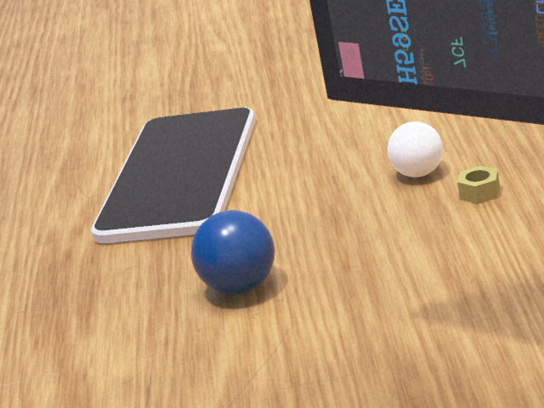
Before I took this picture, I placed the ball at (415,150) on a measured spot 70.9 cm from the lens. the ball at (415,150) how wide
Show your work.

Depth ≈ 70.9 cm (your figure)
Endpoints: (395, 168), (434, 130)
Apparent size = √((434 - 395)² + (168 - 130)²) = 54 px
Focal length ≈ 1360 px
Actual size = depth · apparent size / focal length = 70.9 · 54 / 1360 = 2.8 cm
